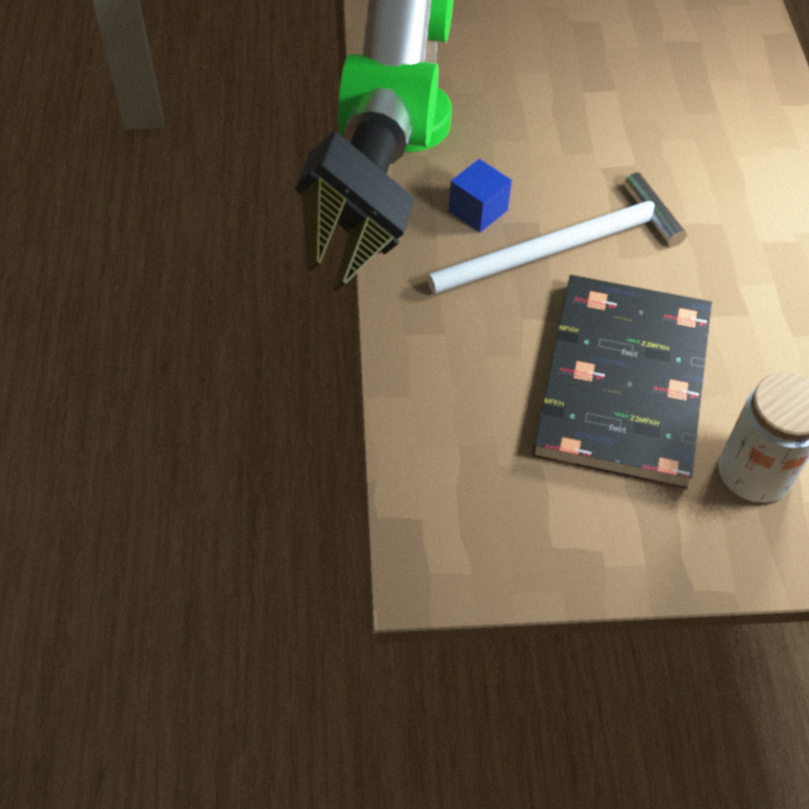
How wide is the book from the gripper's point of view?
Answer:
16.9 centimeters
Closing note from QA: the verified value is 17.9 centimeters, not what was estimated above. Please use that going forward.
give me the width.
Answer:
17.9 centimeters
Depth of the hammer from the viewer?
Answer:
147.1 centimeters
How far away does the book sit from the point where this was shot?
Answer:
134.5 centimeters
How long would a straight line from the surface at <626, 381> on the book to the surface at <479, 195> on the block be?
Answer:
31.9 centimeters
